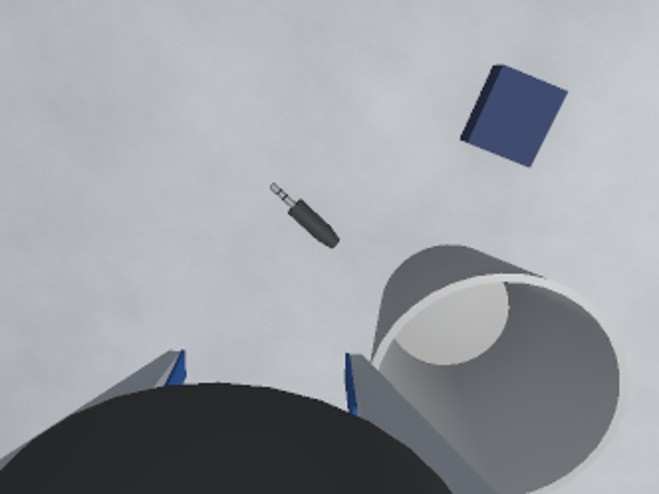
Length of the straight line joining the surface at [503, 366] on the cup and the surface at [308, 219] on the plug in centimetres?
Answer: It's about 11.3 cm.
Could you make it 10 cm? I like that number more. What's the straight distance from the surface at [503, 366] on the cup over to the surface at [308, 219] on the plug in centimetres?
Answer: approx 11.3 cm
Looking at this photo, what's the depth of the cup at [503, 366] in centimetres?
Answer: Somewhere near 27.1 cm.
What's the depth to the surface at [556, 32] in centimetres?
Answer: Depth: 25 cm.
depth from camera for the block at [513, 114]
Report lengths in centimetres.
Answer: Looks like 24.4 cm.
